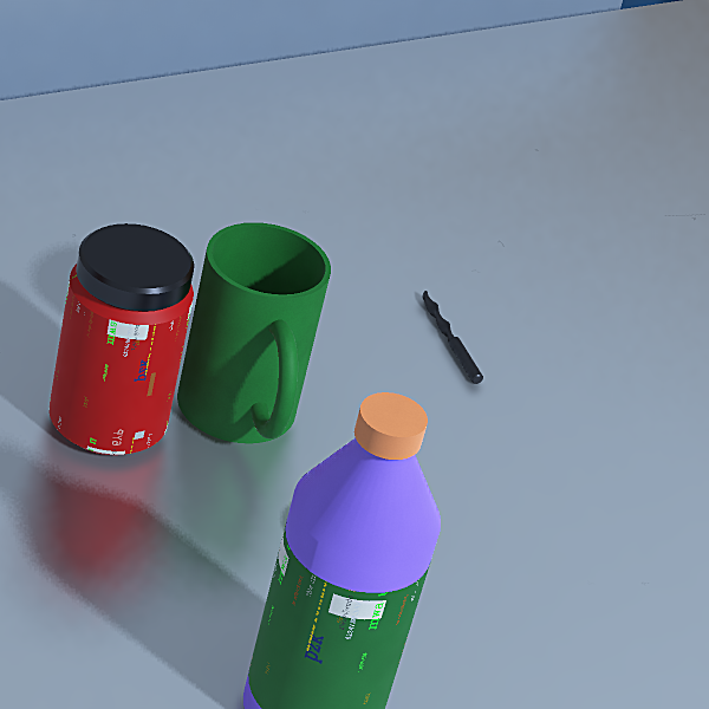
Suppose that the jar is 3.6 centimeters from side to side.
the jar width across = 3.6 centimeters
